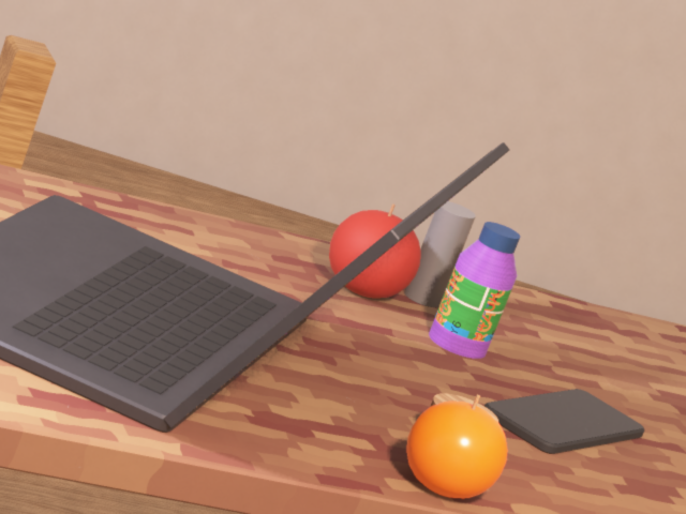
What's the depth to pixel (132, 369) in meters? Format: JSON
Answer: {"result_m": 1.82}
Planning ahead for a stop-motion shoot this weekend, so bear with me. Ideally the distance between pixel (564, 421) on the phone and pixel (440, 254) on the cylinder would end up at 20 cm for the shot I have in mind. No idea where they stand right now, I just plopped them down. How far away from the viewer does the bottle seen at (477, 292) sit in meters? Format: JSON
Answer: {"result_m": 2.11}
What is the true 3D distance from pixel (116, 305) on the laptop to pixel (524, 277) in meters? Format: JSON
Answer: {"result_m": 3.55}
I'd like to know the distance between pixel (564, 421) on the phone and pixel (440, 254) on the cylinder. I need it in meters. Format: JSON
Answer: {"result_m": 0.22}
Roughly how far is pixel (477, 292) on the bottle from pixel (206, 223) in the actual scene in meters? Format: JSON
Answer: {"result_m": 0.24}
